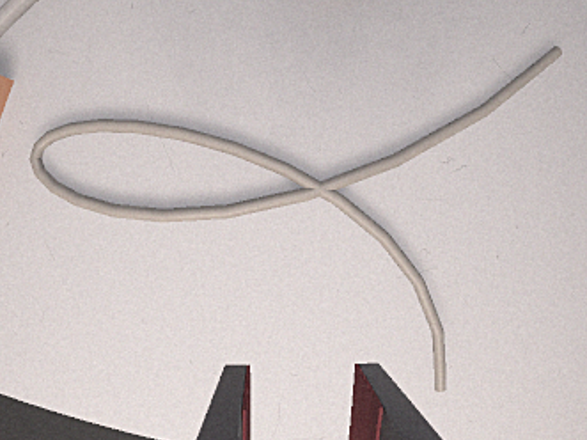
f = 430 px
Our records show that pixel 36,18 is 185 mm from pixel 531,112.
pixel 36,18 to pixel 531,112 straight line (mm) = 185
